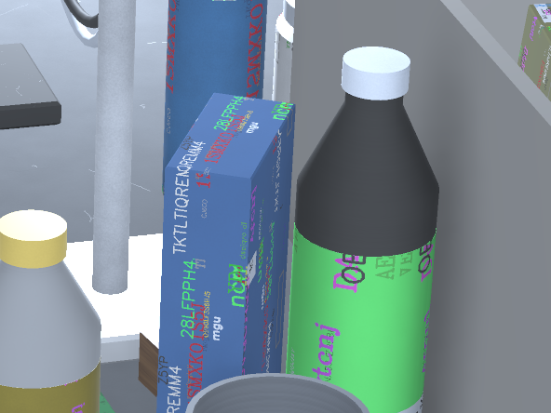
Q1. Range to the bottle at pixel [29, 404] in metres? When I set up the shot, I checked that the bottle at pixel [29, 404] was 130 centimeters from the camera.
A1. 1.3 m.

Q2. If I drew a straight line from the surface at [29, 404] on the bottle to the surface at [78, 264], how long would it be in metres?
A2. Around 0.28 m.

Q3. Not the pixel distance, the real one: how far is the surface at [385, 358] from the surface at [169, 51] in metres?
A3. Around 0.31 m.

